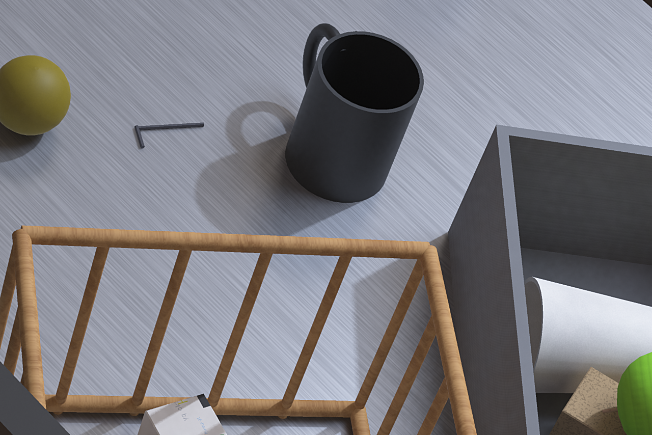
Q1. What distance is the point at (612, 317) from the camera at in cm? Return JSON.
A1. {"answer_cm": 165}

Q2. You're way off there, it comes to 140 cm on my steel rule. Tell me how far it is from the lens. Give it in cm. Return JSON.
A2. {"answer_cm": 140}

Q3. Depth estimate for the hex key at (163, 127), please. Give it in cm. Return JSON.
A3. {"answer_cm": 149}

